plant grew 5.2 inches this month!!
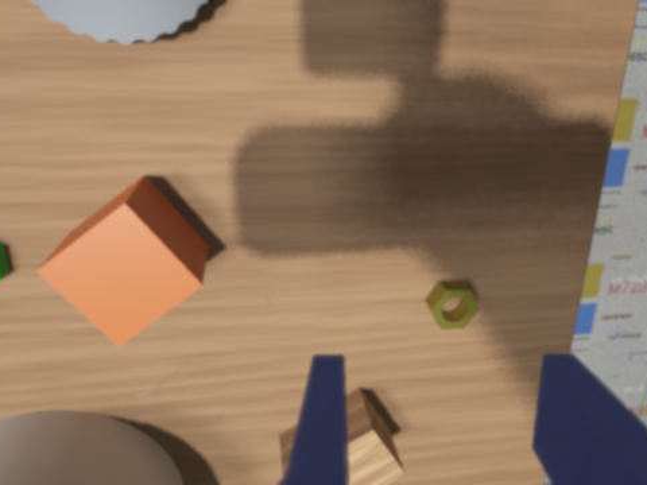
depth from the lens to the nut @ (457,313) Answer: approx. 8.1 inches
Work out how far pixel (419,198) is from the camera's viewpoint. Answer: approx. 7.5 inches
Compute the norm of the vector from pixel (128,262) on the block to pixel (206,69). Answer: approx. 2.5 inches
